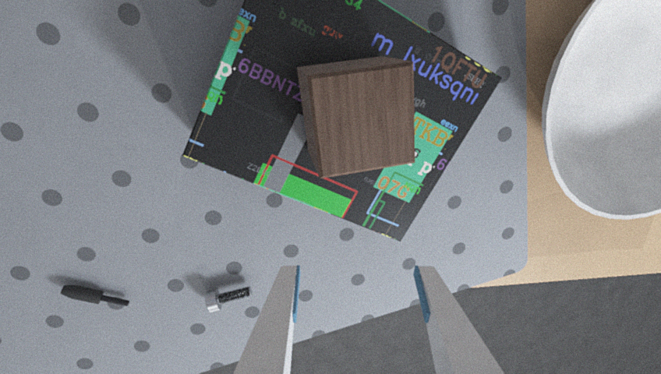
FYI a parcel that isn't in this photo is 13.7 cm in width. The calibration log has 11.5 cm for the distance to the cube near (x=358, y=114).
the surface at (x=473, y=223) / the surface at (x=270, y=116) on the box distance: 14.2 cm
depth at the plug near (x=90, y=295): 18.7 cm
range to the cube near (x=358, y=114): 11.5 cm
